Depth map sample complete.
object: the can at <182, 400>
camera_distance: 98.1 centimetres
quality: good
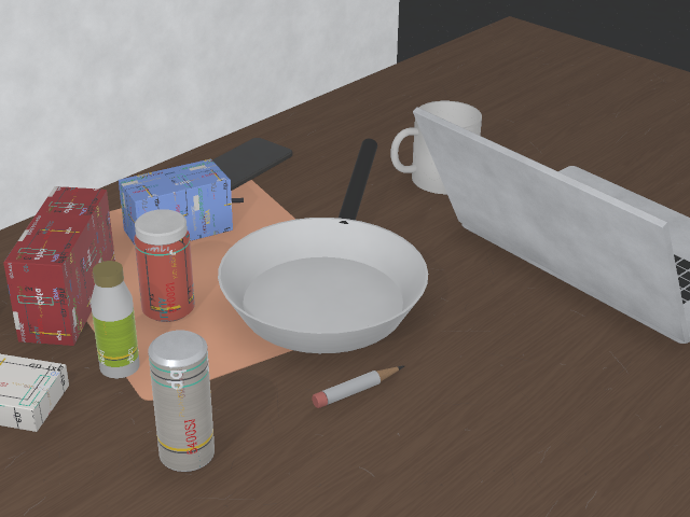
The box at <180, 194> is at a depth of 133.7 centimetres.
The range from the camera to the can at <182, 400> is 98.1 centimetres.
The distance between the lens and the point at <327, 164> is 156.1 centimetres.
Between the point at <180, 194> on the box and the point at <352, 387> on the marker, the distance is 36.7 centimetres.
